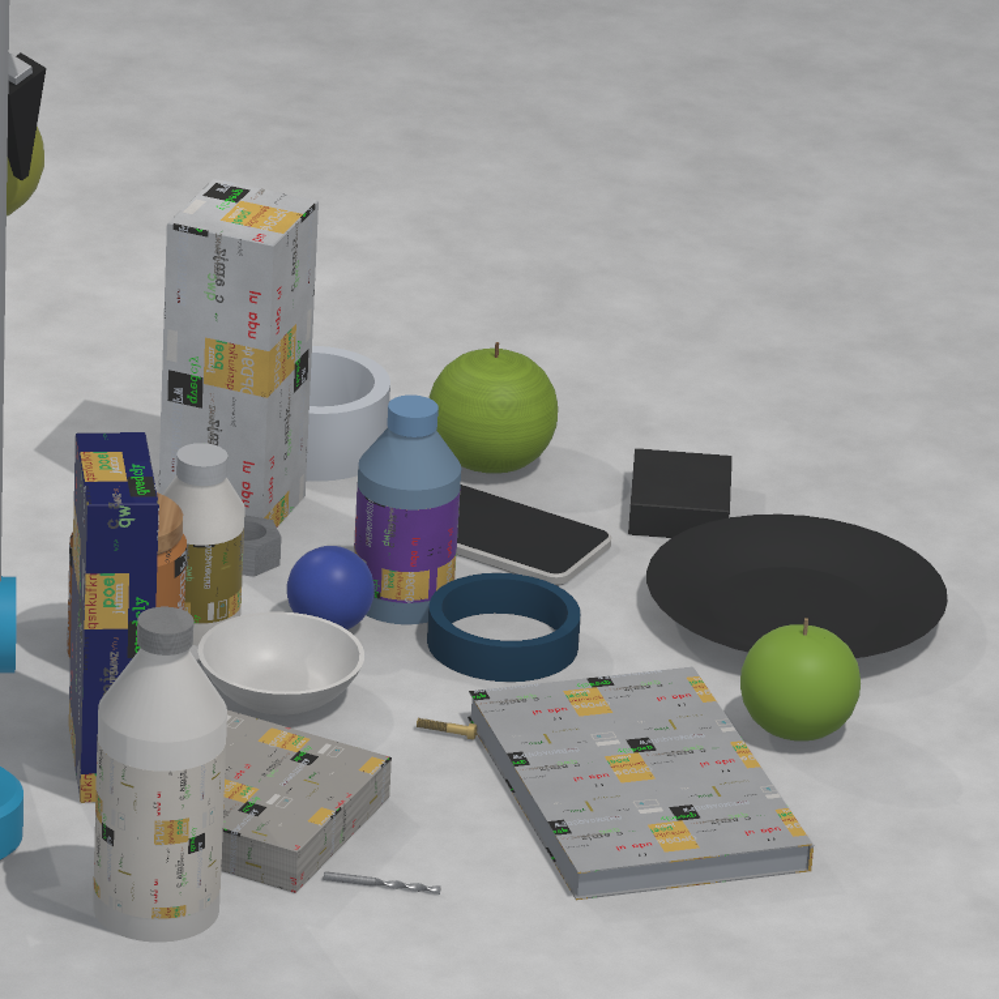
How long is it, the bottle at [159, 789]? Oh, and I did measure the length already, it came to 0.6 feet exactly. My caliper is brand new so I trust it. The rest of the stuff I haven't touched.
It's 0.6 feet long.

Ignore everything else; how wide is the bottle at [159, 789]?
0.2 feet wide.

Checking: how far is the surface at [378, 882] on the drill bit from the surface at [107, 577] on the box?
I get 0.7 feet.

